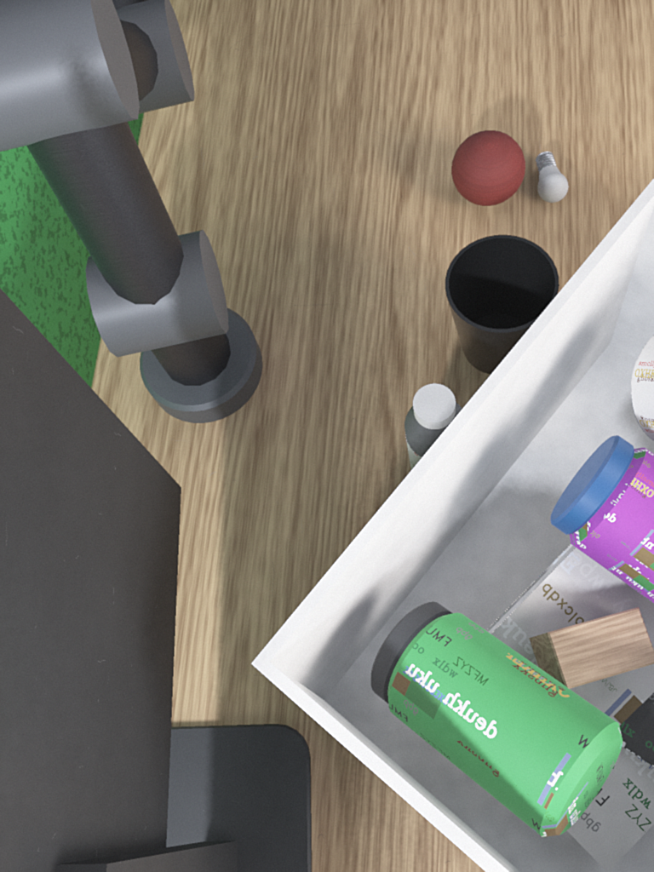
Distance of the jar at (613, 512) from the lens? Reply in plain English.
About 56.5 centimeters from the camera.
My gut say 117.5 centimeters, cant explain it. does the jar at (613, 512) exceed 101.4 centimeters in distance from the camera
no
